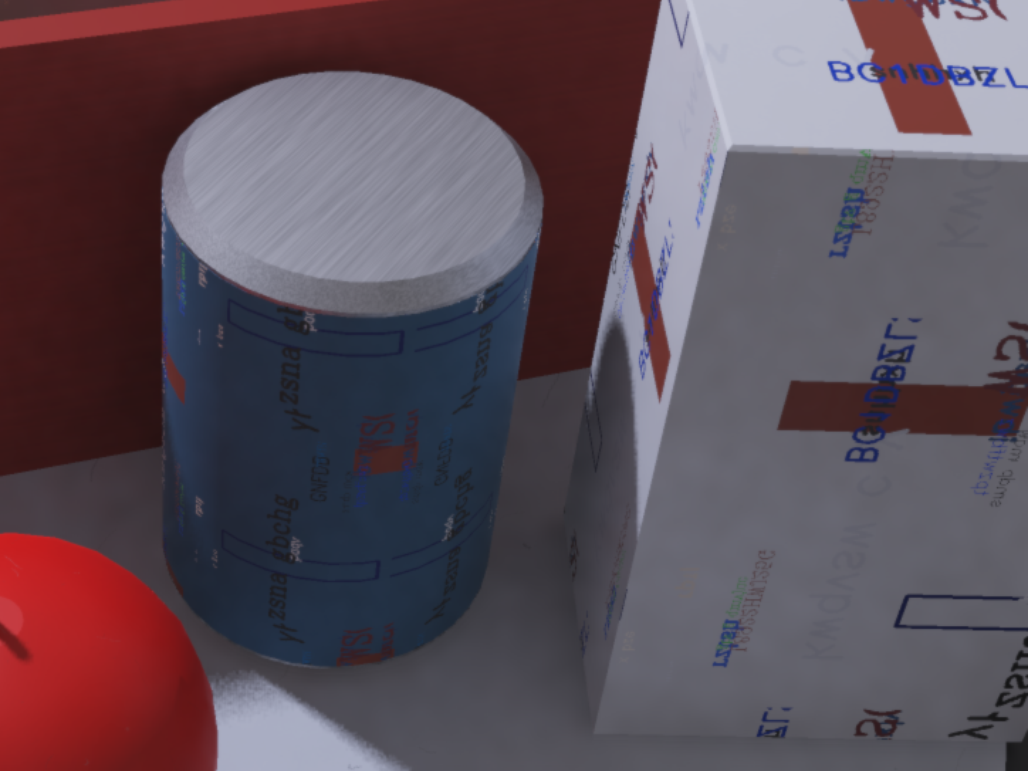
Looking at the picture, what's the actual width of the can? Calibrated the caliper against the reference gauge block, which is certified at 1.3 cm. ~7.1 cm.
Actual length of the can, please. ~12.6 cm.
